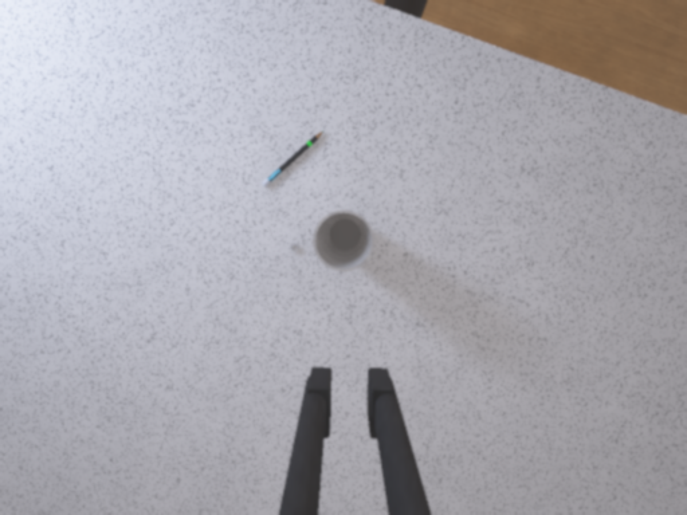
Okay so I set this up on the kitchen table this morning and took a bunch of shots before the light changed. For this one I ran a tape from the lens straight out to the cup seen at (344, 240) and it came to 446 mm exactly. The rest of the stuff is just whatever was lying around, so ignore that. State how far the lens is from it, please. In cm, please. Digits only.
44.6
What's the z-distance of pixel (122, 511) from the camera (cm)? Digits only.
50.9
